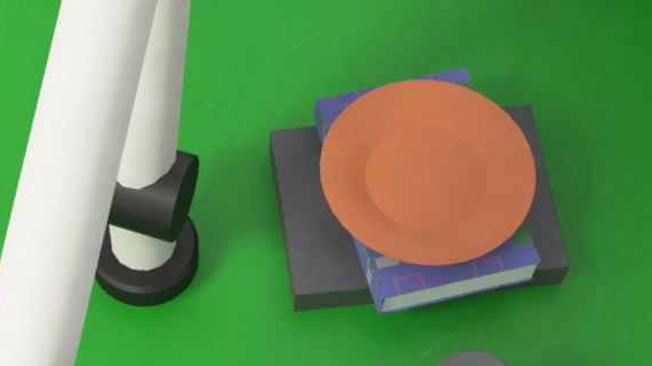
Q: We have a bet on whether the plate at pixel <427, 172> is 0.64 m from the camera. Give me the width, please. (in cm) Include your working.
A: Depth ≈ 125.0 cm
Edge pixels: (320, 172), (535, 172)
Size in the image = 535 - 320 = 215 px
Focal length ≈ 1470 px
Physical size = depth × size in the image / focal length = 125.0 × 215 / 1470 = 18.3 cm
